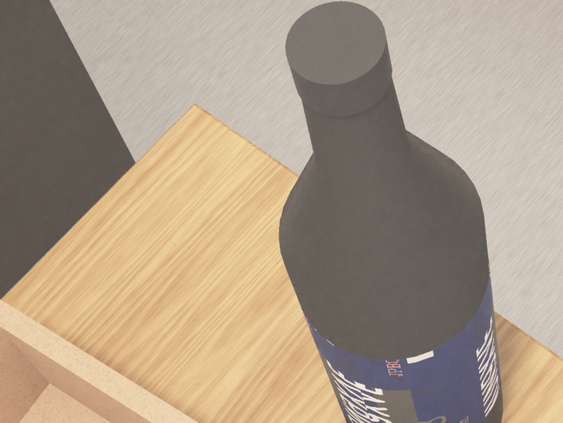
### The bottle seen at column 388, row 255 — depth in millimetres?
about 457 millimetres

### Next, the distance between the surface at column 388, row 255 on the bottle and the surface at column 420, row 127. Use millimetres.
about 1401 millimetres

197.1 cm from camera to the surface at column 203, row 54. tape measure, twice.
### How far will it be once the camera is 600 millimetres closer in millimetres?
1371 millimetres

